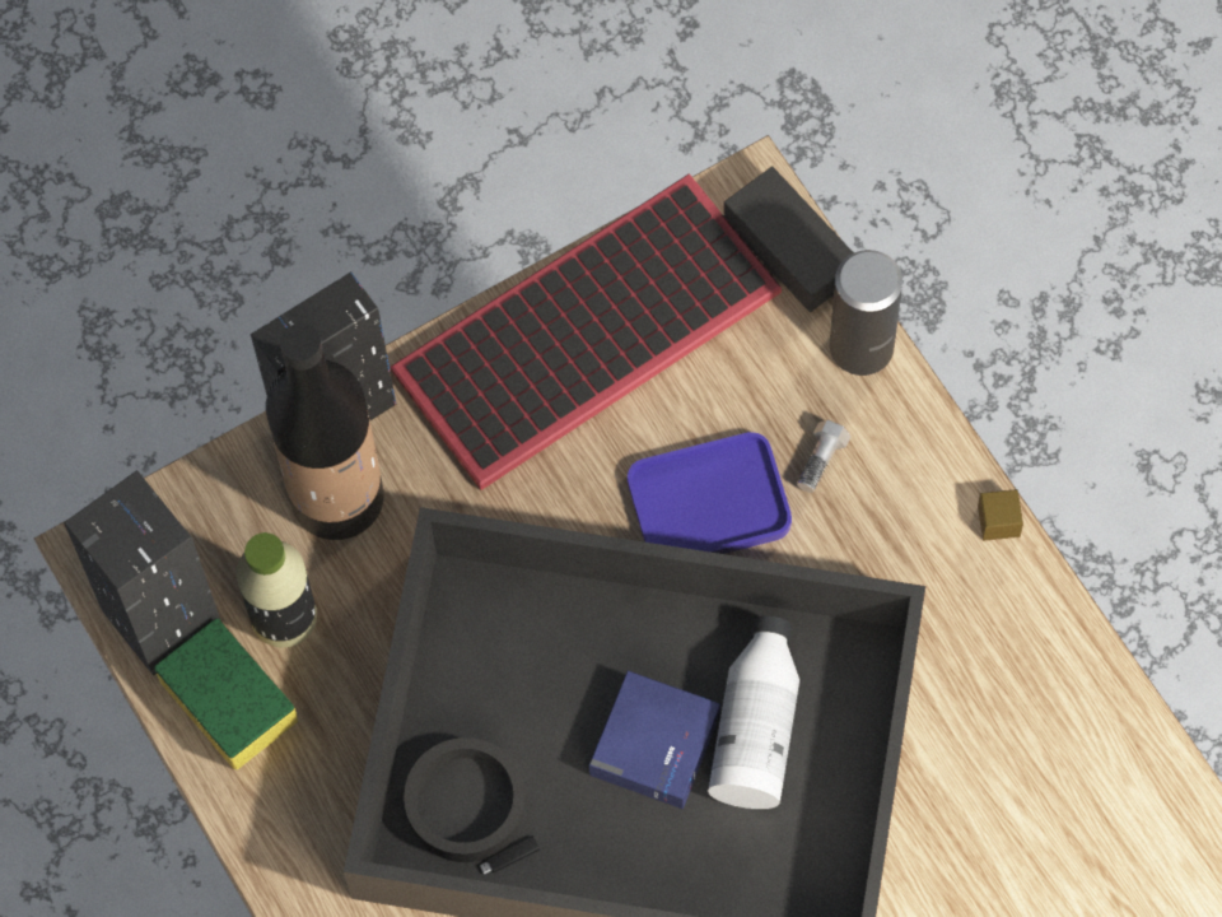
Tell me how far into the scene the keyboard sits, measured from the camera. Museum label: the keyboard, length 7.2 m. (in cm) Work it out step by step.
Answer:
7.2 m can't be right, so I'll go by the picture.
Physical span ~ 30.1 cm
Endpoints: (435, 428), (735, 231)
Span in the image = sqrt((735 - 435)**2 + (428 - 231)**2) = 359 px
Focal length ~ 3610 px
Depth = focal length * physical span / span in the image = 3610 * 30.1 / 359 = 302.7 cm
